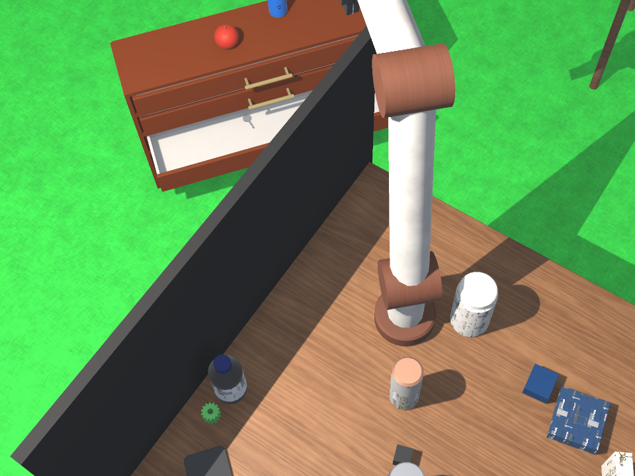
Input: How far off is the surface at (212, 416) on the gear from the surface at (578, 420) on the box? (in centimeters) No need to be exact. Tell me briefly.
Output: The distance is about 63 cm.
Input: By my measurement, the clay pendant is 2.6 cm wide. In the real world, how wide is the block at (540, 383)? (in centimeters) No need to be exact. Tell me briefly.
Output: Just about 4 cm.
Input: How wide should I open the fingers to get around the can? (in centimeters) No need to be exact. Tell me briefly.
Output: Maybe 5 cm.
